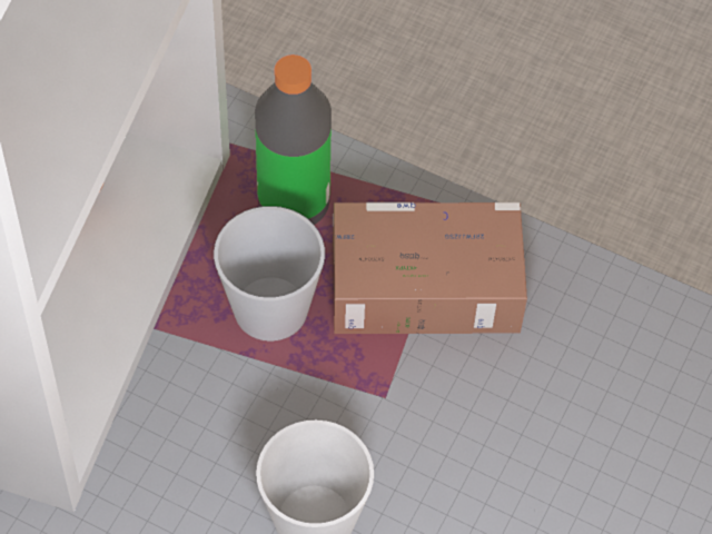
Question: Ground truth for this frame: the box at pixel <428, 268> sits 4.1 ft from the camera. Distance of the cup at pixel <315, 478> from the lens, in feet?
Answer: about 4 ft

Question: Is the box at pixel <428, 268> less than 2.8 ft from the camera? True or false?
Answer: false

